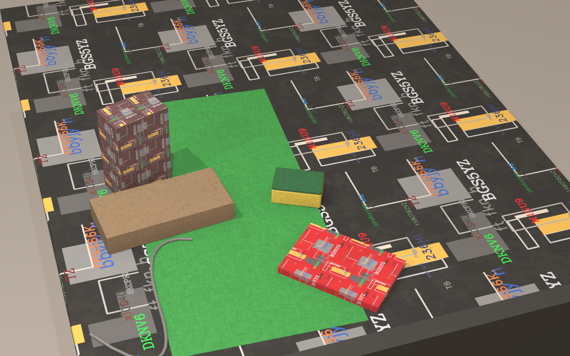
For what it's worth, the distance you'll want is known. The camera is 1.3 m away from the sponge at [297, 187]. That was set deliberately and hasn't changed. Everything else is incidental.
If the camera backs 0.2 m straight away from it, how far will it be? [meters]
1.5 m.
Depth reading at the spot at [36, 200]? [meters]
About 2.12 m.
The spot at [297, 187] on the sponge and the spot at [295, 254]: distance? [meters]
About 0.11 m.
